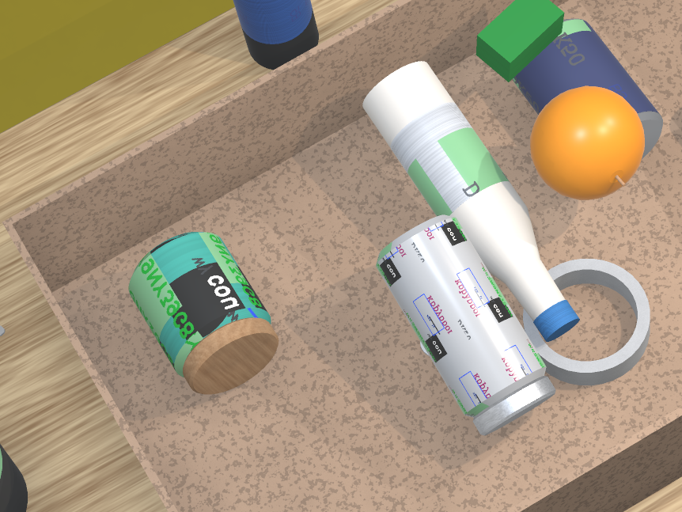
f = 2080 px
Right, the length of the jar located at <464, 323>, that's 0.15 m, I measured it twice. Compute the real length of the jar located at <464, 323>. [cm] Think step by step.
True span = 15.0 cm, as given
There's nothing to calculate: the length is 15.0 cm.
